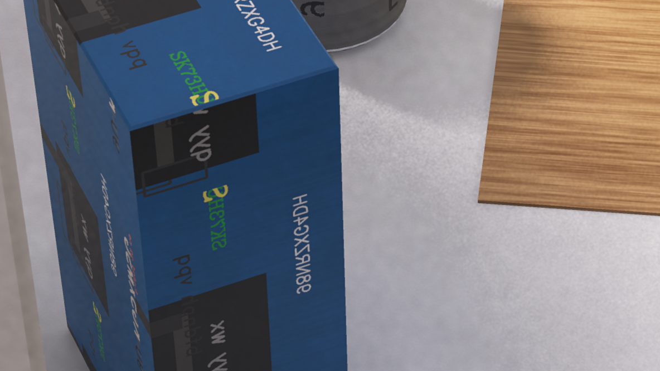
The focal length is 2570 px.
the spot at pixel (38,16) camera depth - 74 cm
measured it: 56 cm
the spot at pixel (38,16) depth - 56 cm
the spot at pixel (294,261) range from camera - 55 cm
